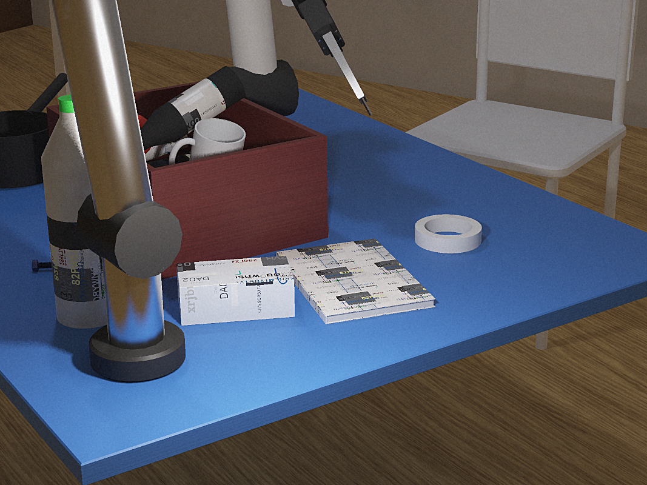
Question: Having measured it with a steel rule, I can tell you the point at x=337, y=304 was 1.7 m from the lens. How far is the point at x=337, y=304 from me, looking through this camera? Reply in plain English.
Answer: The point at x=337, y=304 is at a depth of 1.7 m.

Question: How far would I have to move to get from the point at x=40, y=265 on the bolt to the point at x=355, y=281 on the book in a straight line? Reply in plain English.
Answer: Measured in 3D, the distance from the point at x=40, y=265 on the bolt to the point at x=355, y=281 on the book is 0.47 m.

